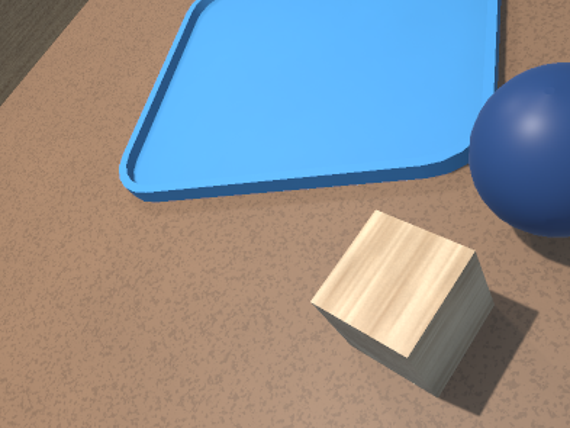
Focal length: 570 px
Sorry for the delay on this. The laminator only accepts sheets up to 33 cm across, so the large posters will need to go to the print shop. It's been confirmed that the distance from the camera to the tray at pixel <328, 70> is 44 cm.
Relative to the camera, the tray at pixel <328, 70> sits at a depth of 44 cm.
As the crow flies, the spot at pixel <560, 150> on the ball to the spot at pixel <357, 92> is 20 cm.
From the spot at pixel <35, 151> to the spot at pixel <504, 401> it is 48 cm.
